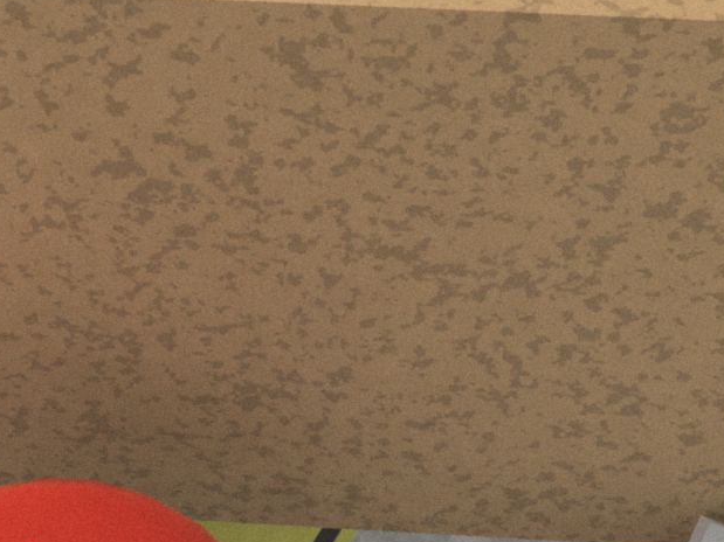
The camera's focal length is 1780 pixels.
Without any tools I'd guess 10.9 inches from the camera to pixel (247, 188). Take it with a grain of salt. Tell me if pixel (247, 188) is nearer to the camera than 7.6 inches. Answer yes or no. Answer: No
